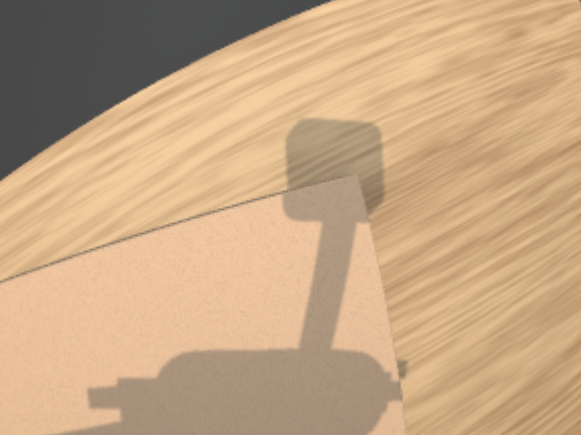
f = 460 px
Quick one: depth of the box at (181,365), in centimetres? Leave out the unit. 21.2
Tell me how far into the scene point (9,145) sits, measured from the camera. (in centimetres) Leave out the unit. 22.3
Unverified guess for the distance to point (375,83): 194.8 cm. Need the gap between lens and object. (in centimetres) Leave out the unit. 25.8
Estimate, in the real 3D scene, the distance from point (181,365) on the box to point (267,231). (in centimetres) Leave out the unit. 7.9
